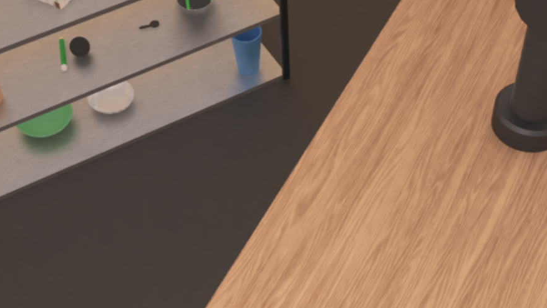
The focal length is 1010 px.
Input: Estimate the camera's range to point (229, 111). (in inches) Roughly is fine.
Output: 85 inches or so.
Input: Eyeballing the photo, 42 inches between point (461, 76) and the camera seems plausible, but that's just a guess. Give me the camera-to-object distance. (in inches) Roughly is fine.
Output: Approximately 45 inches.
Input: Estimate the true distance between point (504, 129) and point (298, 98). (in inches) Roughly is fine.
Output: approx 44 inches
